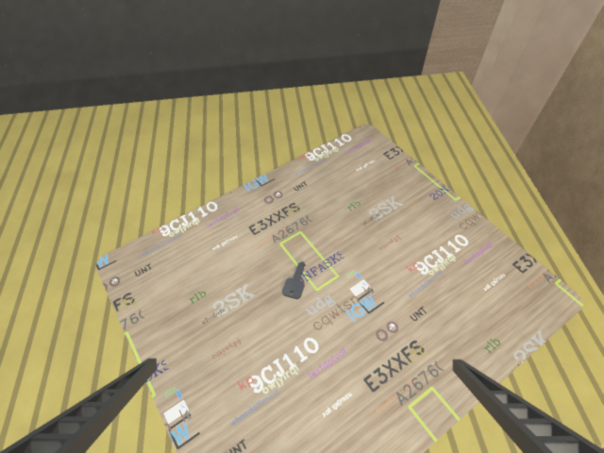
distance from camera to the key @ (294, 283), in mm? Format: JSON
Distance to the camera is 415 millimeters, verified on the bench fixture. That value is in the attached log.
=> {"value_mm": 415}
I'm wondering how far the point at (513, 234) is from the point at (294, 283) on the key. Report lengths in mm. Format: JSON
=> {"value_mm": 260}
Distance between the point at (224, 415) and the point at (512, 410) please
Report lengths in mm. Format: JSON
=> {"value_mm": 294}
